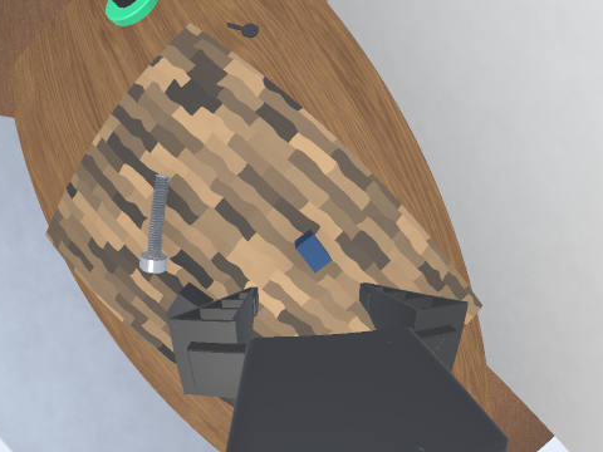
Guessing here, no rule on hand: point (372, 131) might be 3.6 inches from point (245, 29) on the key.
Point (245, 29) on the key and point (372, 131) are 8.7 inches apart.
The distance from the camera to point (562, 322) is 18.8 inches.
